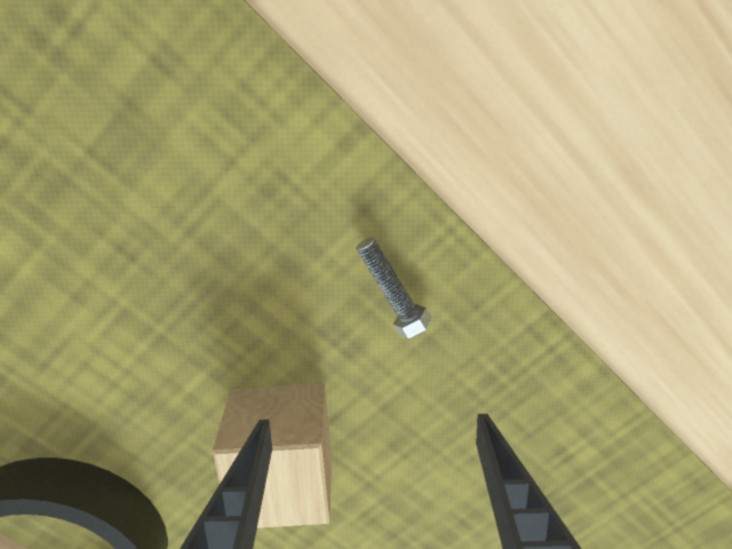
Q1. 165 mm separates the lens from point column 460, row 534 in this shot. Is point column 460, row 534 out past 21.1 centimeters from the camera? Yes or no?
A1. No

